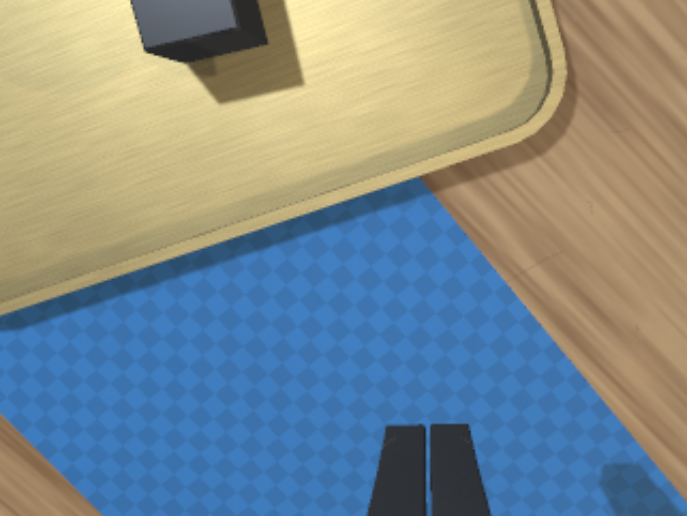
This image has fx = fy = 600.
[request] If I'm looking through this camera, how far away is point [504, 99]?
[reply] 23.2 cm
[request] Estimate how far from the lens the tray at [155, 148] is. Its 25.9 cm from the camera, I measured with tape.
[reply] 25.9 cm
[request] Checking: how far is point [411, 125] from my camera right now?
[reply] 24 cm
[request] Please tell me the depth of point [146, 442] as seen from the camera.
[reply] 29.1 cm
